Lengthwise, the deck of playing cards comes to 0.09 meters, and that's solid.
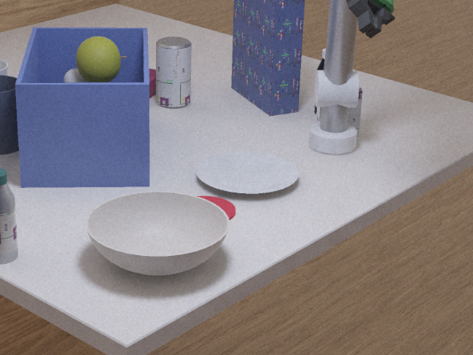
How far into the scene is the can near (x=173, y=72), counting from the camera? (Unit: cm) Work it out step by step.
Actual size ≈ 13.2 cm
Endpoints: (173, 36), (173, 108)
Size in the image = 108 - 36 = 72 px
Focal length ≈ 1060 px
Depth = focal length × actual size / size in the image = 1060 × 13.2 / 72 = 194.3 cm
